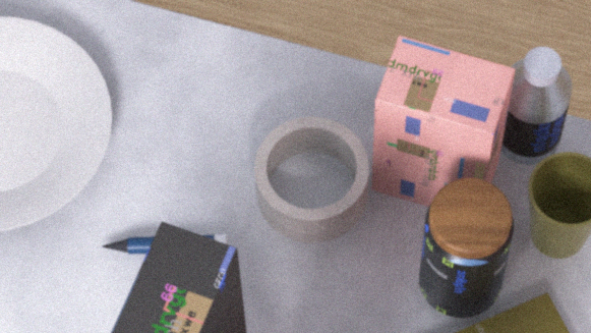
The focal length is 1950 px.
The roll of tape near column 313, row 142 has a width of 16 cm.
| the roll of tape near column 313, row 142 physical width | 16 cm |
